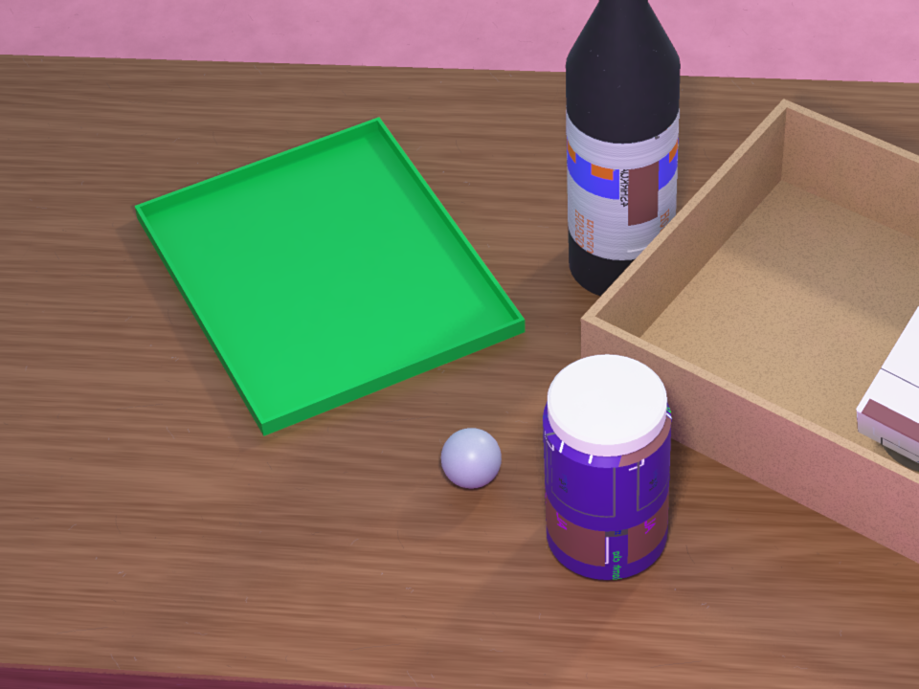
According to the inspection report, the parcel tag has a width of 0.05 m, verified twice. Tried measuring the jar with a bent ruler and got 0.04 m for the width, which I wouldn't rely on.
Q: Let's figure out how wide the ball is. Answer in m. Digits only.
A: 0.04
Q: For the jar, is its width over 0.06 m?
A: yep
